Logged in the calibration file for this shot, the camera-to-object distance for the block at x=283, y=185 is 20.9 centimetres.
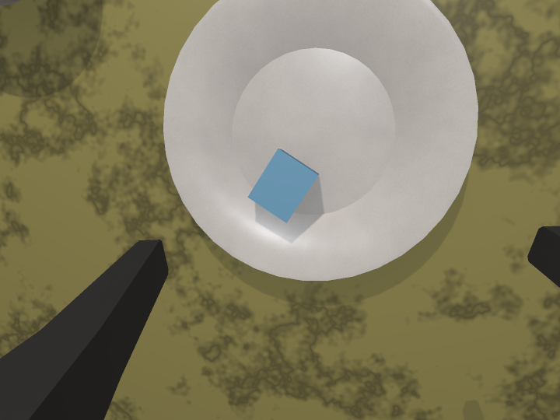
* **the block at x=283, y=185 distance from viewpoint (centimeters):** 20.9
